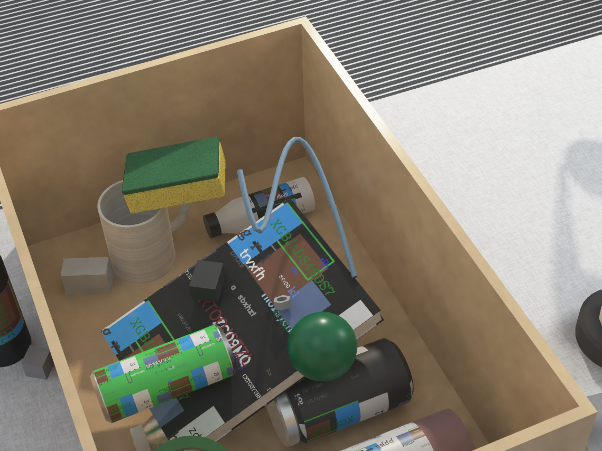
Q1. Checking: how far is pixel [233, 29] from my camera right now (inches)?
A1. 101.4in

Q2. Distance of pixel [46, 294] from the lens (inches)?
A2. 48.9in

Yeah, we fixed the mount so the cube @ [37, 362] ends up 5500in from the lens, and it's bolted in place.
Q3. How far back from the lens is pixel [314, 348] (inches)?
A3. 38.2in

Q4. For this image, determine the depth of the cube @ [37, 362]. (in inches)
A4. About 45.3in, going by the photo. Is 5500in a typo?

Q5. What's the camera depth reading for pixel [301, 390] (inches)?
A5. 41.6in

